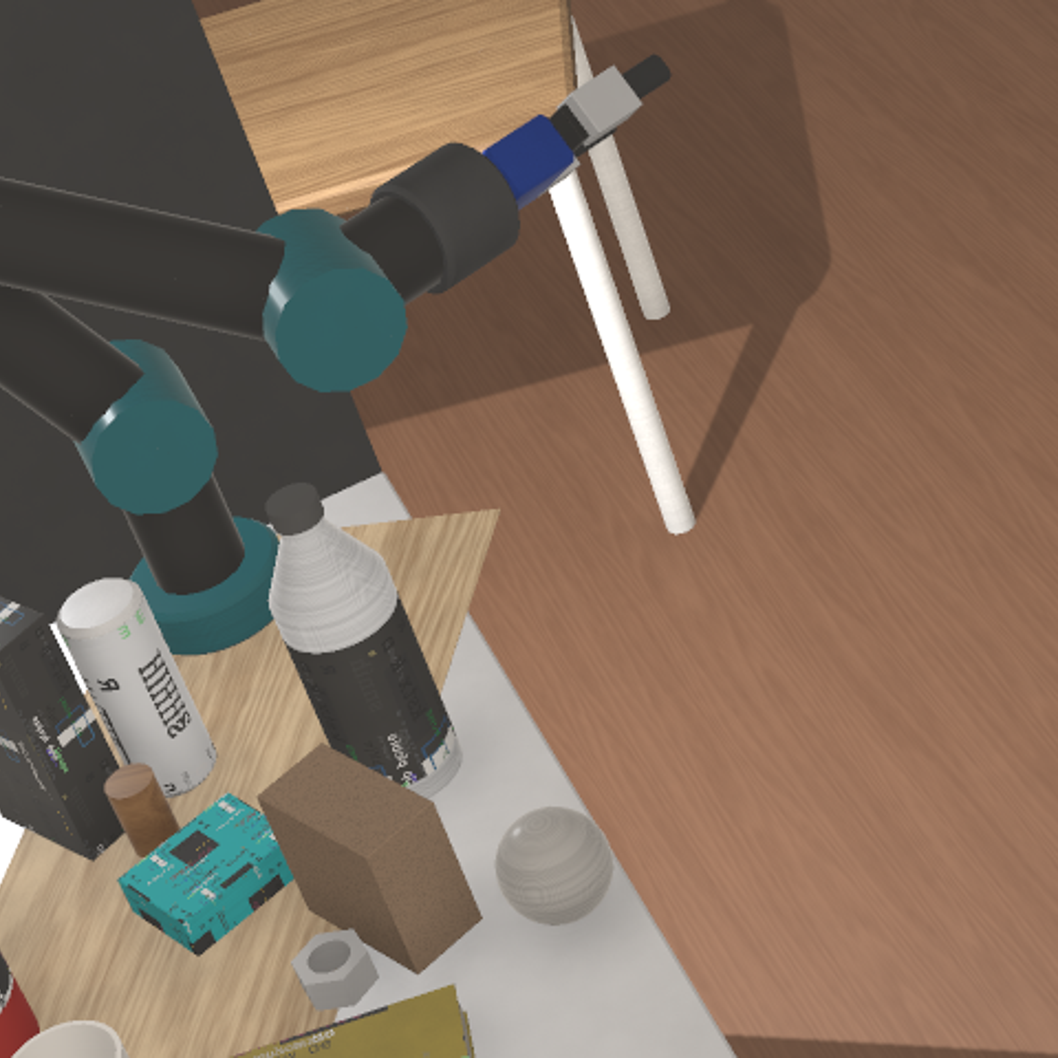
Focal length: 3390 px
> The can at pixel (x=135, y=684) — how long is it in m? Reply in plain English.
The true length of the can at pixel (x=135, y=684), not its pixel size, is 0.14 m.
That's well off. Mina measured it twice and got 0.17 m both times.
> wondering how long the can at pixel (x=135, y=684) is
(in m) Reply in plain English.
Along its longest axis, the can at pixel (x=135, y=684) measures 0.17 m.
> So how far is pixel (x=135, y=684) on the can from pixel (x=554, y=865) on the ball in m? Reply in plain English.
In the real scene, pixel (x=135, y=684) on the can and pixel (x=554, y=865) on the ball are separated by 0.38 m, point to point.
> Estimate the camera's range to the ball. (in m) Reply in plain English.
Along the camera's viewing axis, the ball is 2.16 m out.
